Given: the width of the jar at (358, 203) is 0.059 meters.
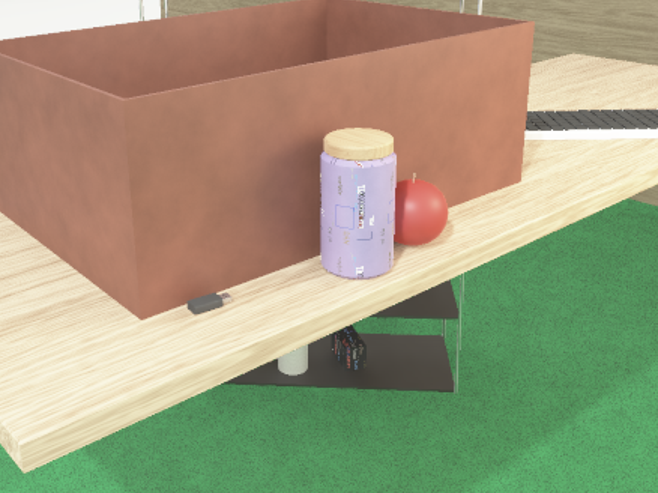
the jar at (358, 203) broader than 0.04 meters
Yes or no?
yes
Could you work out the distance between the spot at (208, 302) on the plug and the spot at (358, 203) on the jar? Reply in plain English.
Straight-line distance, the spot at (208, 302) on the plug to the spot at (358, 203) on the jar: 0.145 meters.
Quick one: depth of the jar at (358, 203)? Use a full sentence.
Seen from the camera, the jar at (358, 203) lies at a depth of 0.663 meters.
